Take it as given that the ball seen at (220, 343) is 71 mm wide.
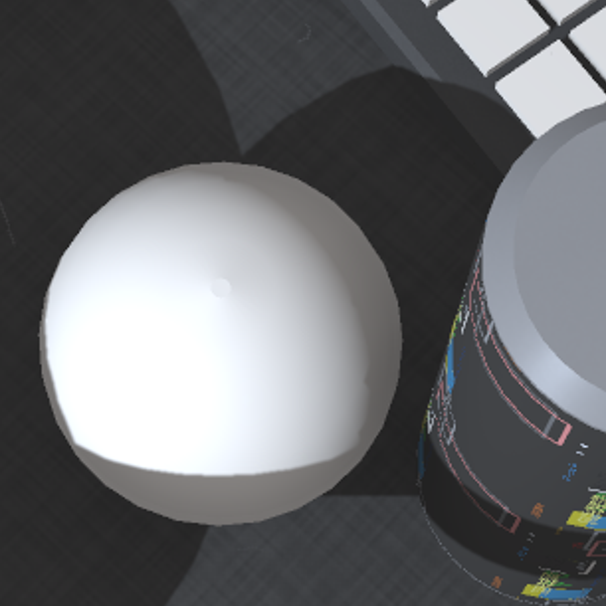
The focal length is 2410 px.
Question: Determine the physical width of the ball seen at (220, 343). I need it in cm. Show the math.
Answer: True size: about 7.1 cm (from the question)
No estimate is needed, so the answer is 7.1 cm.
